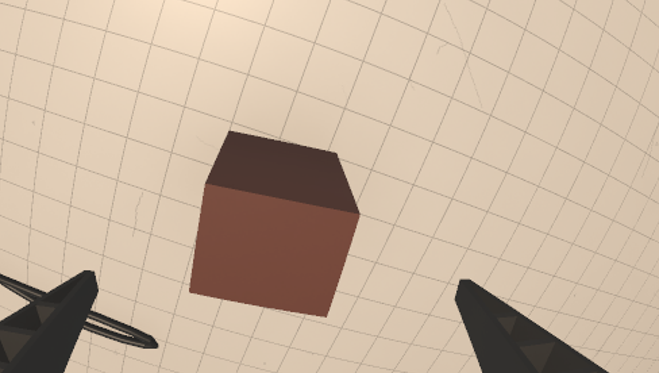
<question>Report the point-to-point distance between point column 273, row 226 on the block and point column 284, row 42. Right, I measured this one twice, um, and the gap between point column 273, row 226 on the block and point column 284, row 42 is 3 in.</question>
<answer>3 in</answer>
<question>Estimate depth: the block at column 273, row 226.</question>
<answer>4.9 in</answer>
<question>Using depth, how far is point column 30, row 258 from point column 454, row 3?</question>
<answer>9 in</answer>
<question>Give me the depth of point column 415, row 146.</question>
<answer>7.3 in</answer>
